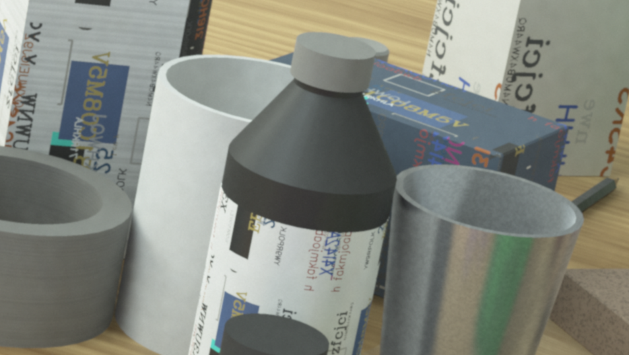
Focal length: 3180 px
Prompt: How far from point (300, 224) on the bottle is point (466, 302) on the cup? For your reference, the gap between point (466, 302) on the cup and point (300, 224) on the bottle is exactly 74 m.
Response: Roughly 74 millimeters. The 74 m figure must have the wrong number or unit.

